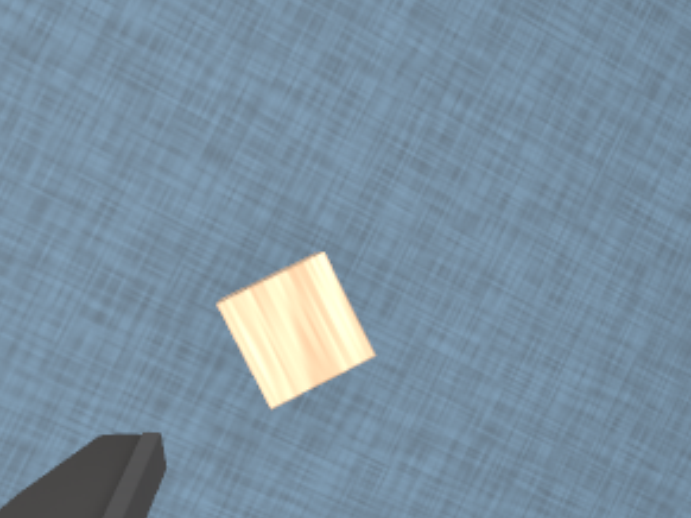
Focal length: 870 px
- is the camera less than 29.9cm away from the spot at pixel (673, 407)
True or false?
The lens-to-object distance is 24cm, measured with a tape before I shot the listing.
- true
